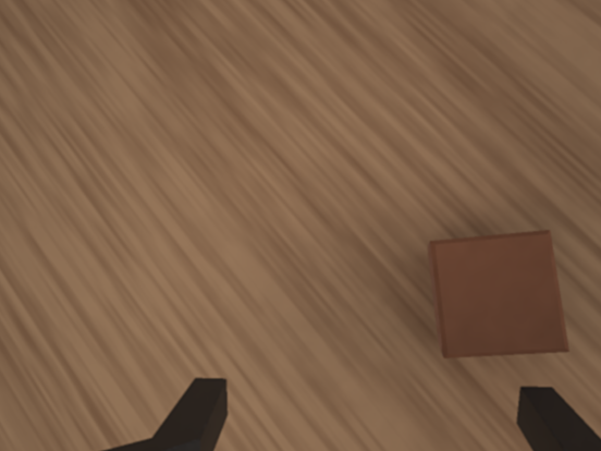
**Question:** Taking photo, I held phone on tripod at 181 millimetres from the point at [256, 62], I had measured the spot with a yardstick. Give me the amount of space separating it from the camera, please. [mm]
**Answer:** 181 millimetres

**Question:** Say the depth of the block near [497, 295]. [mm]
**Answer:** approximately 120 millimetres

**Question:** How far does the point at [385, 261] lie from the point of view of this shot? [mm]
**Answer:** approximately 160 millimetres

